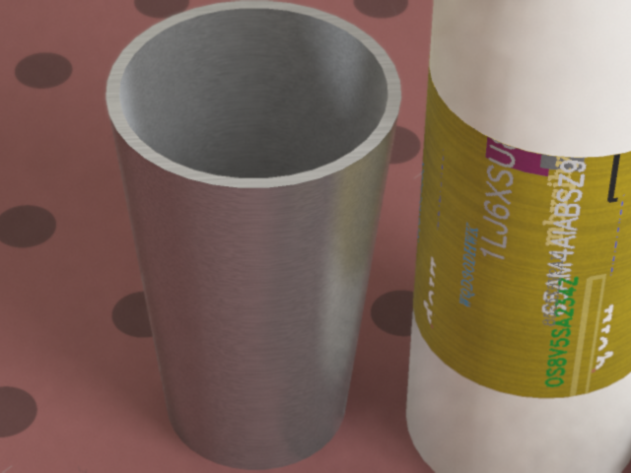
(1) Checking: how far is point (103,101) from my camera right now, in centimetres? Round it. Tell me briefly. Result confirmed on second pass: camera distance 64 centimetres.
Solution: 64 centimetres from the camera.
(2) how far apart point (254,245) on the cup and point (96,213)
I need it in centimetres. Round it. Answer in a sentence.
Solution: It comes to 14 centimetres.
